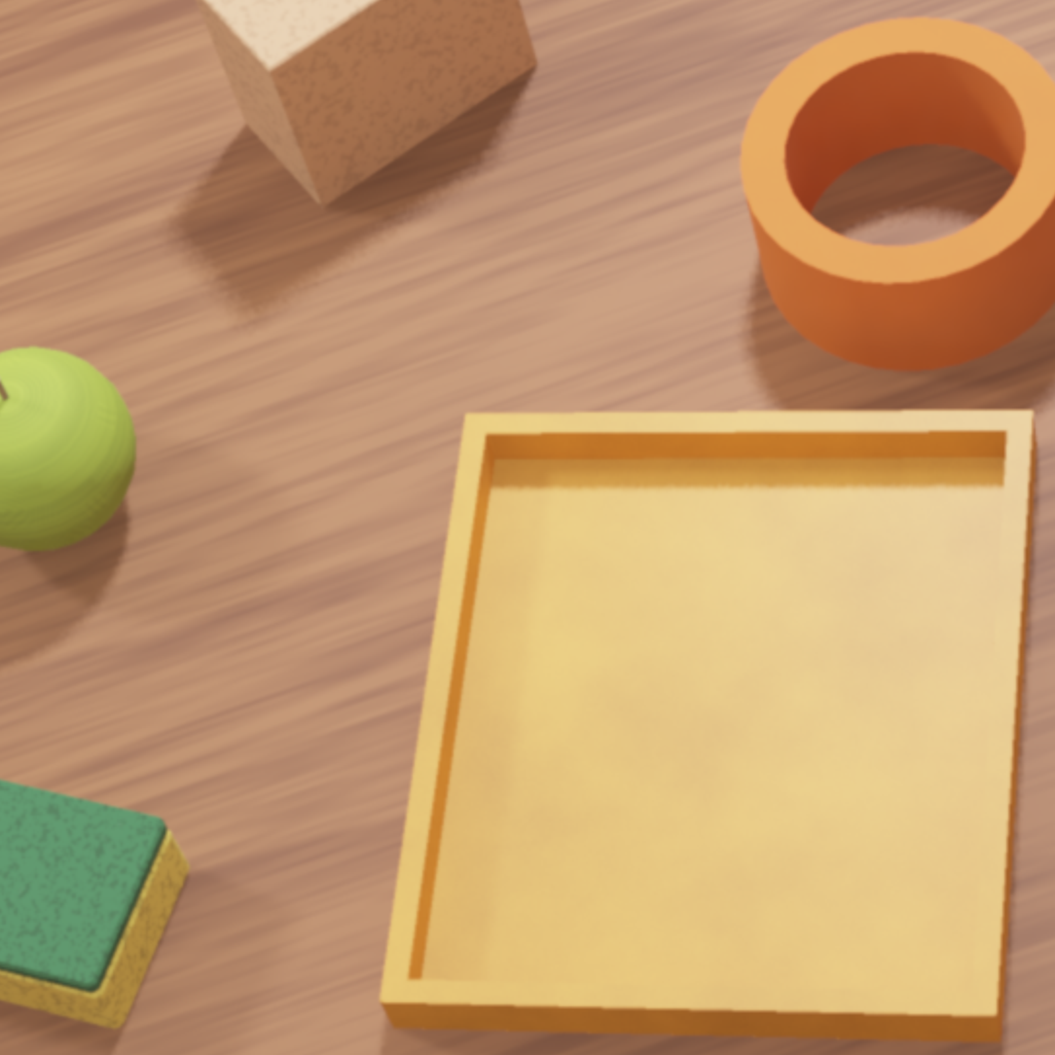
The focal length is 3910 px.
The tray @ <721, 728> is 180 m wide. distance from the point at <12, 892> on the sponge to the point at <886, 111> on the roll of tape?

My estimate is 377 mm.

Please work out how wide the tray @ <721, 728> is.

That 180 m doesn't fit this picture. I'd estimate 179 mm.

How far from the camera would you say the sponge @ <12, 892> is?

1153 mm or so.

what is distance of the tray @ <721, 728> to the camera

It's 1177 mm away.

